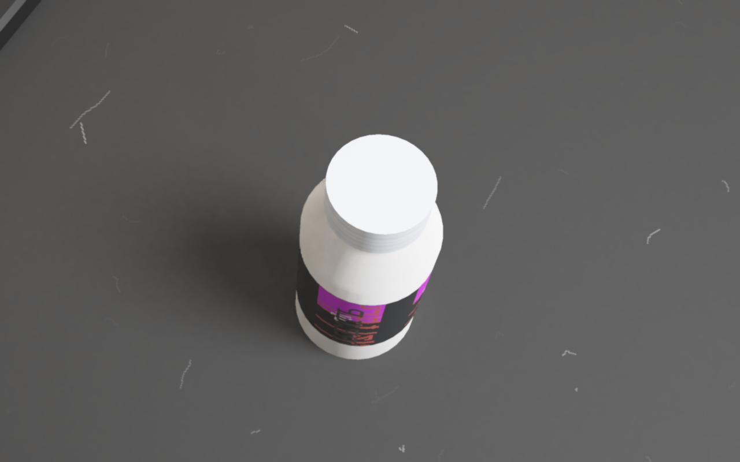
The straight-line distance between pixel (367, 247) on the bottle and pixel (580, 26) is 190 millimetres.
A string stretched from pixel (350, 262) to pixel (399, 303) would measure 27 millimetres.
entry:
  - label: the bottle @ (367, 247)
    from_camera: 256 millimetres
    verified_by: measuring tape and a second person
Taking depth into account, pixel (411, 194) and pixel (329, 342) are 84 millimetres apart.
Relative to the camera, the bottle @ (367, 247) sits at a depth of 256 millimetres.
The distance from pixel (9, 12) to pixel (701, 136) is 275 millimetres.
